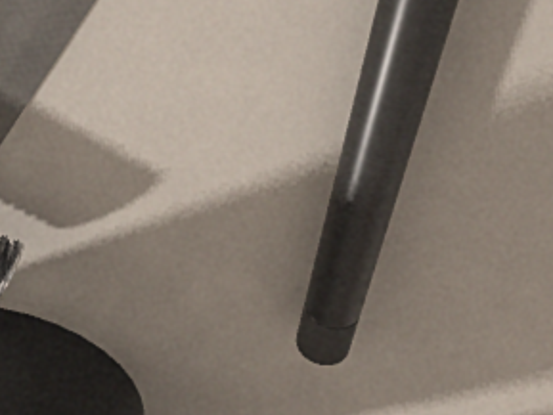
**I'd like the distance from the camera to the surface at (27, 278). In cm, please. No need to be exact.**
Approx. 19 cm

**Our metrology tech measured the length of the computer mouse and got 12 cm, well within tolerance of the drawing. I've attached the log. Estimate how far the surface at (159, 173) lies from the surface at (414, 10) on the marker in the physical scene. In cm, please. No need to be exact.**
Approx. 7 cm

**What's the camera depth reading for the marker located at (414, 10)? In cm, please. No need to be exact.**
Approx. 13 cm

